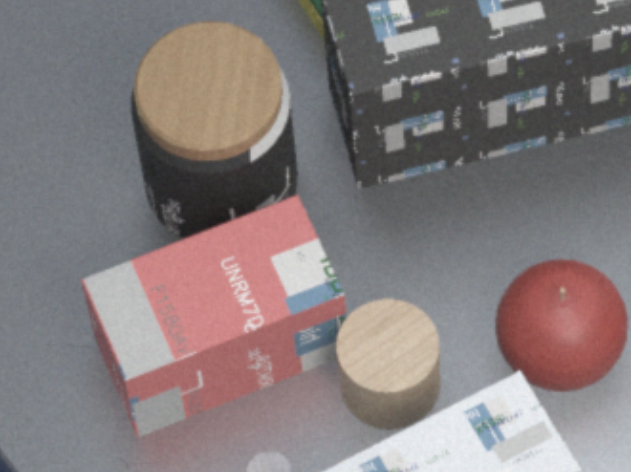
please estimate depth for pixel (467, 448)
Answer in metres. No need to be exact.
about 1.9 meters

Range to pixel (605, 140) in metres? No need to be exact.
about 2 meters

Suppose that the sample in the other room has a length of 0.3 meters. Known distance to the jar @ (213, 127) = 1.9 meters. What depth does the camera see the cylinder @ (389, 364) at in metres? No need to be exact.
about 1.9 meters

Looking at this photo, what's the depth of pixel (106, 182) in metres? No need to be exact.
about 2 meters

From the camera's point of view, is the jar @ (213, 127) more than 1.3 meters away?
yes

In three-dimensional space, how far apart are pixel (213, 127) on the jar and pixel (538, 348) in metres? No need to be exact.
about 0.2 meters

